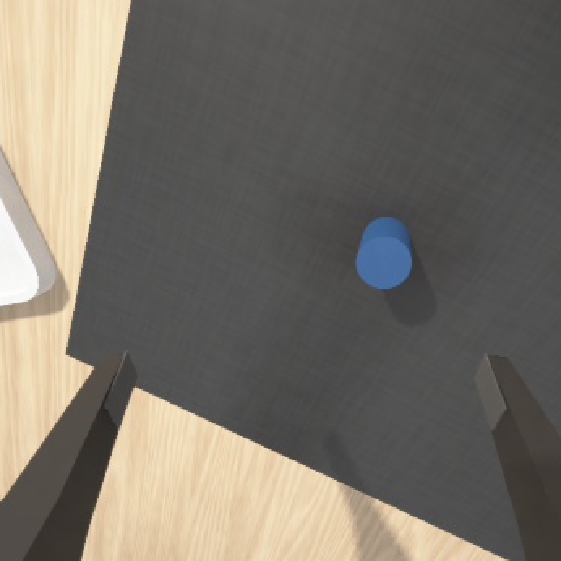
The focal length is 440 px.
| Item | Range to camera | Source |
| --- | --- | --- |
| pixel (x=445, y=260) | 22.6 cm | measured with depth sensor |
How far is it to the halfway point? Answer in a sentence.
It works out to 11.3 cm.
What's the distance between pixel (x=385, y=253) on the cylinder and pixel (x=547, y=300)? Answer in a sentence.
I get 9.9 cm.
